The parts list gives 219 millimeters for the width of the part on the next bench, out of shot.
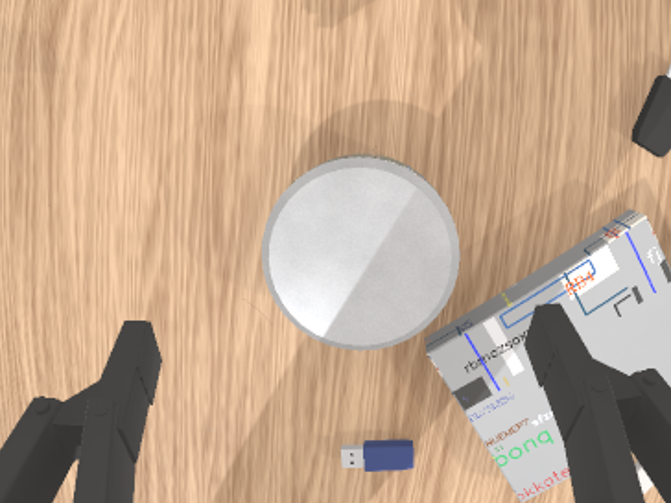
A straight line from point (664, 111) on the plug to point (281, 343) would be 221 millimeters long.
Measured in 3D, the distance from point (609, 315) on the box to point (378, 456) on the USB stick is 135 millimeters.
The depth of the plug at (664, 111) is 241 millimeters.
